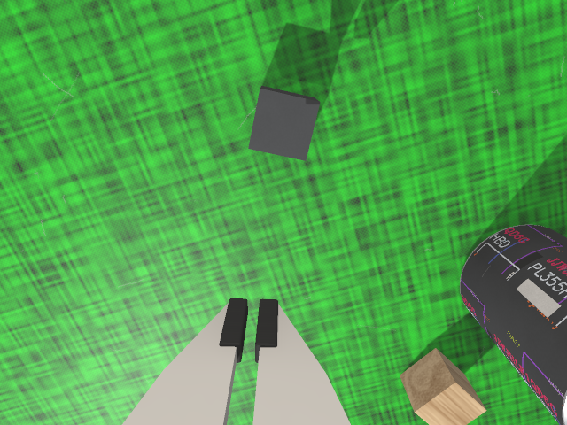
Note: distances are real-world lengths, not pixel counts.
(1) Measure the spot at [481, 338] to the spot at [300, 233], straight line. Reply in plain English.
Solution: approx 15.1 cm
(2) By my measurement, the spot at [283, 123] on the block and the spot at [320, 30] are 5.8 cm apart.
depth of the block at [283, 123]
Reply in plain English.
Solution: The camera is 20.5 cm from the block at [283, 123].
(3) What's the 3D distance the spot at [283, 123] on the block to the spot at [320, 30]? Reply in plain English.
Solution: It's 5.8 cm.
